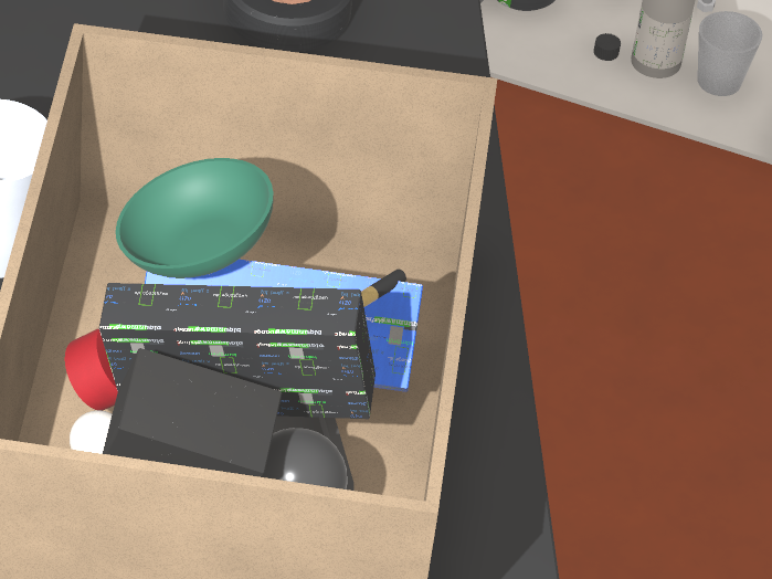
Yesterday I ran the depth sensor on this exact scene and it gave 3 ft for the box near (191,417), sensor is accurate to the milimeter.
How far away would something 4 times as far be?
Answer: 12 ft
